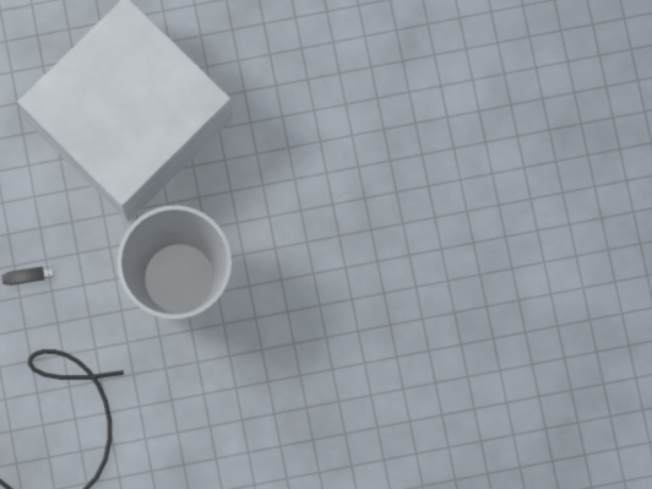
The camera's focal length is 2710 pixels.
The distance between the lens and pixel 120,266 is 2 m.
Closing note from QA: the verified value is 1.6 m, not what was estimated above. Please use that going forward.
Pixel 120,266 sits 1.6 m from the camera.
